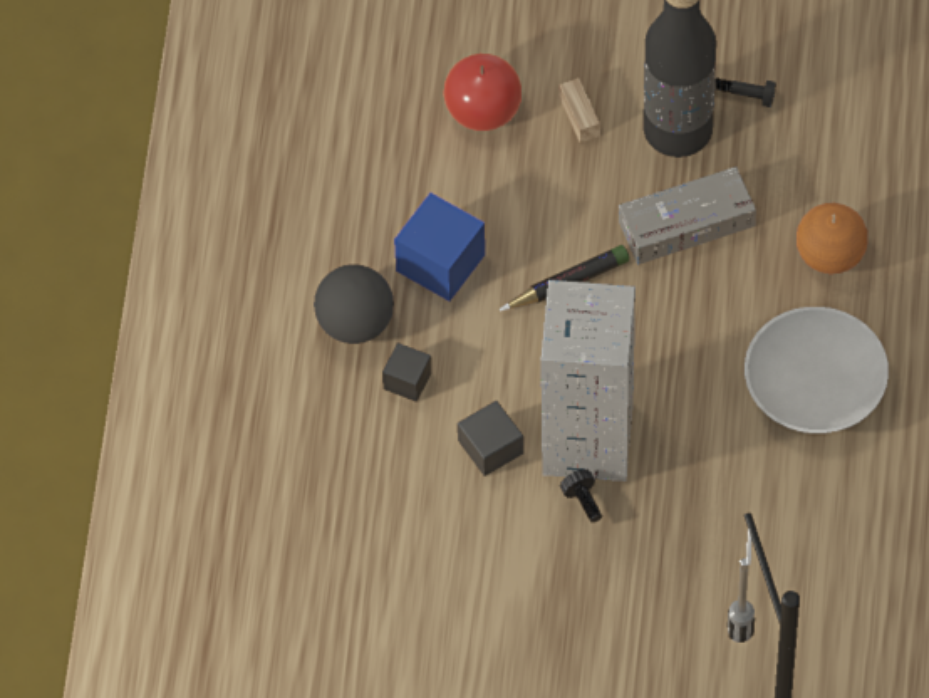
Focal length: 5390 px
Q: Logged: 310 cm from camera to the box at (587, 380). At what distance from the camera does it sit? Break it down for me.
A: Distance ≈ 310.0 cm (as stated)
Answer: 310.0 cm
